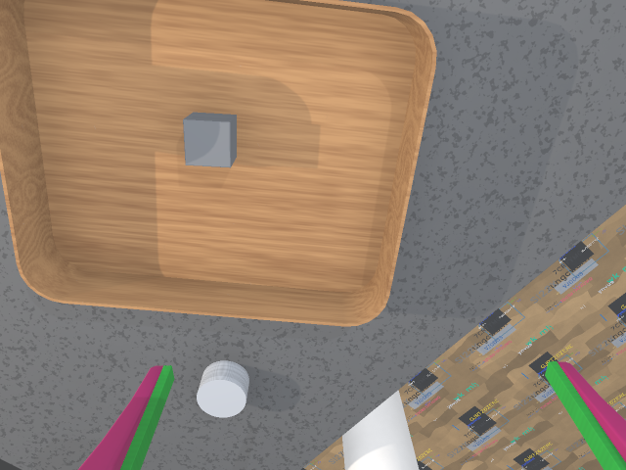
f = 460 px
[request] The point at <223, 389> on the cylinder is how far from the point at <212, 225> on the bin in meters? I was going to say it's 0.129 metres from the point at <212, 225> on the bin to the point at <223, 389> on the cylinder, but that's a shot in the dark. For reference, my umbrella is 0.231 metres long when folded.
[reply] 0.155 metres
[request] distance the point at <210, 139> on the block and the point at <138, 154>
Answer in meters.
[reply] 0.074 metres
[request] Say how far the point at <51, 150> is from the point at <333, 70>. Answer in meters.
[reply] 0.224 metres
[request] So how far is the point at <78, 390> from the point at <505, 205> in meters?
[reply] 0.436 metres
